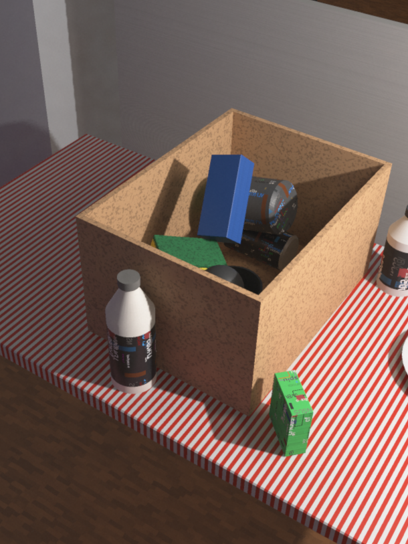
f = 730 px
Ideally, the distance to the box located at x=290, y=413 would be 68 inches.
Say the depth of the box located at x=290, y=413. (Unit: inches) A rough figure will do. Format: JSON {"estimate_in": 37}
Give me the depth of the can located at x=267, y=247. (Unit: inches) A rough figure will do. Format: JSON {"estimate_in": 49}
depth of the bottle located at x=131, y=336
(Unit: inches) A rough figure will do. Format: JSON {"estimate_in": 39}
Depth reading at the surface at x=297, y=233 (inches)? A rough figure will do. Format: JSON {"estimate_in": 52}
